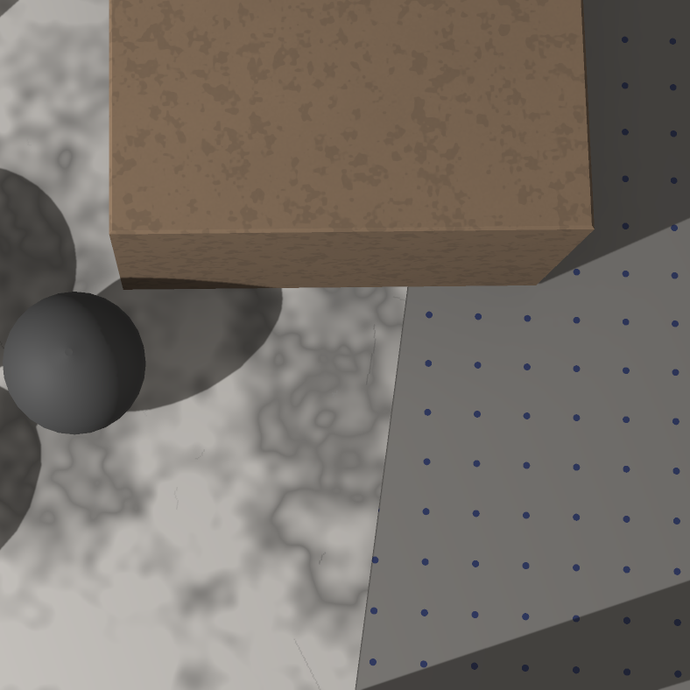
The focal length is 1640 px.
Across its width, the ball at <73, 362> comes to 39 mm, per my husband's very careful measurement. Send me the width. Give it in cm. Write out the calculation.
Real span ≈ 3.9 cm (as stated)
There's nothing to calculate: the width is 3.9 cm.
